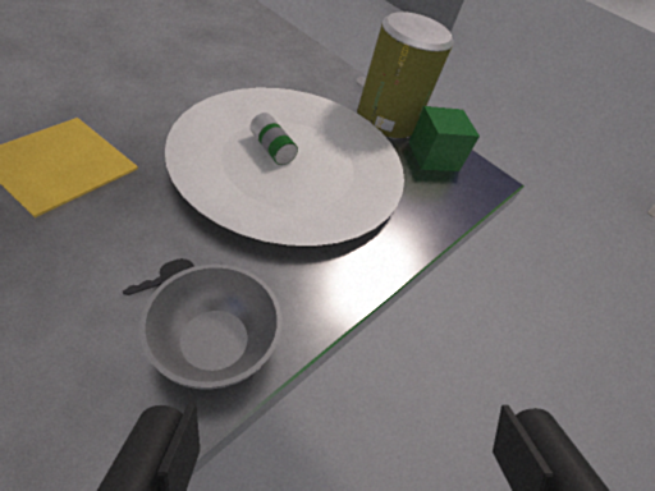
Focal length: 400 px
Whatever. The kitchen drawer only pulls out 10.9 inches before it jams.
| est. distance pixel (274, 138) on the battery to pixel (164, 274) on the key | 6.4 inches |
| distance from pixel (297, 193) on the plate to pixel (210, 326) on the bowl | 5.9 inches |
